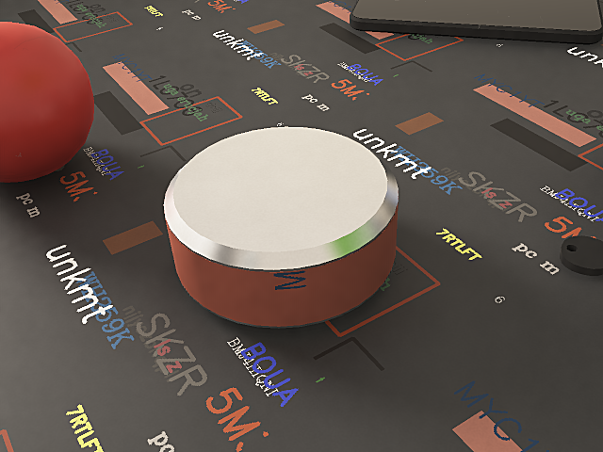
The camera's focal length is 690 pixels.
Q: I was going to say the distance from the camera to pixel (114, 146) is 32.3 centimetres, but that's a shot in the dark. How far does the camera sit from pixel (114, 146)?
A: 34.1 centimetres
